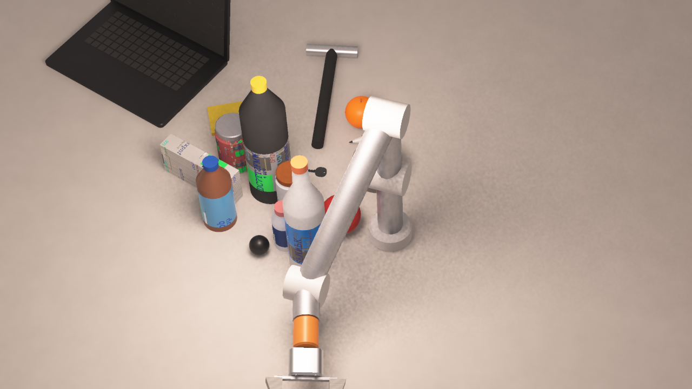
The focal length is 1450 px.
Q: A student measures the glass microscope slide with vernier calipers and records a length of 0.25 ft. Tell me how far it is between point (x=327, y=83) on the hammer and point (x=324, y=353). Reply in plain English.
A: They're about 2.1 ft apart.
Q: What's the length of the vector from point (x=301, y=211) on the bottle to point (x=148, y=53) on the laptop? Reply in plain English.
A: My estimate is 2.3 ft.
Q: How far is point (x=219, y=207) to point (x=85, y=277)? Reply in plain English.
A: About 1 ft.
